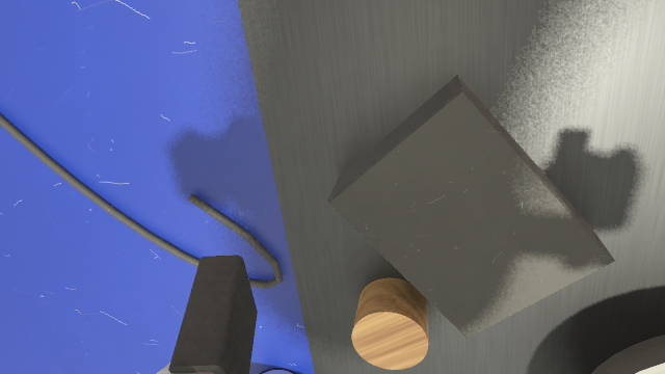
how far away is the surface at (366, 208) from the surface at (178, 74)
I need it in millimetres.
99 mm
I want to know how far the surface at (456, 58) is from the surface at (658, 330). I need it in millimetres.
150 mm
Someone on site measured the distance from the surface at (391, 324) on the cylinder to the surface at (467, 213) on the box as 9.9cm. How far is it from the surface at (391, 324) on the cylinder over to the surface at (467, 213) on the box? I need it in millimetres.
99 mm
